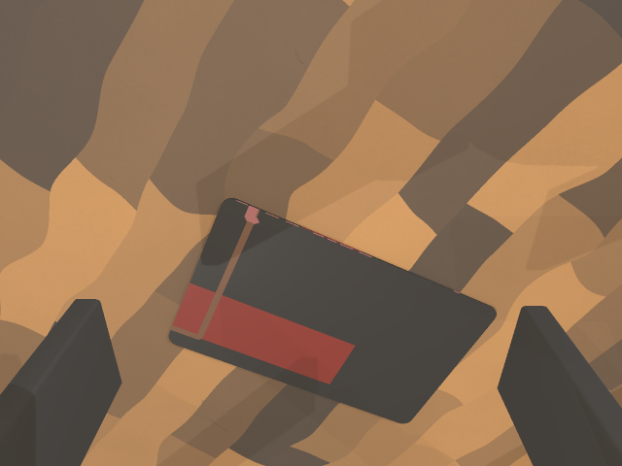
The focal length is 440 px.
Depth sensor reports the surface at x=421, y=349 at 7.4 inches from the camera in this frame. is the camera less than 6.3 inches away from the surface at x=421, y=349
No
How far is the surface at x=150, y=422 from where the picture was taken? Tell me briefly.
That's 8.4 inches.
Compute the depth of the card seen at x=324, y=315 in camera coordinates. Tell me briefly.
It's 7.1 inches away.
